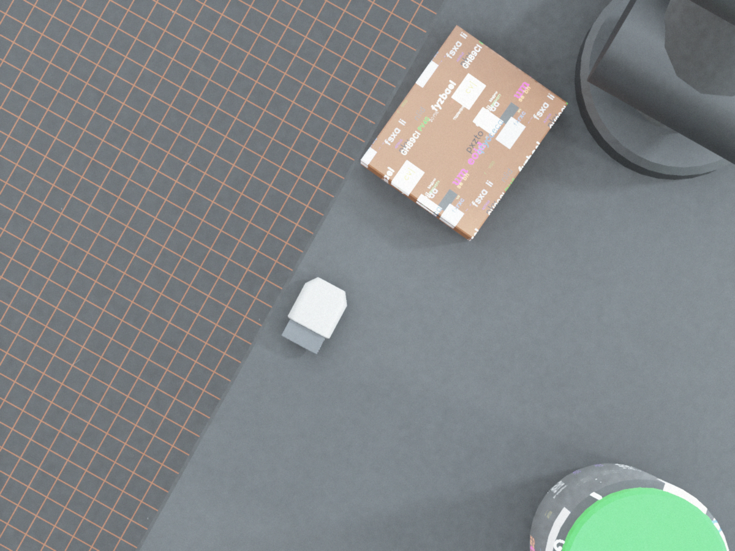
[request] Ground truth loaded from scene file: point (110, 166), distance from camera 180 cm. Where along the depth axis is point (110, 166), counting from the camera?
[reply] You said it's 180 cm.
